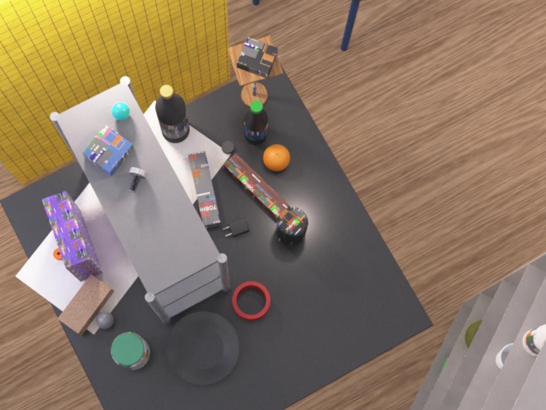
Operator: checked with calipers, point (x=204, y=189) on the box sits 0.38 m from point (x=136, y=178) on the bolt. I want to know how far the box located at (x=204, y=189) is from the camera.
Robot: 2.1 m.
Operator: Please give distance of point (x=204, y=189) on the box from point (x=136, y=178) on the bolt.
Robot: It's 0.38 m.
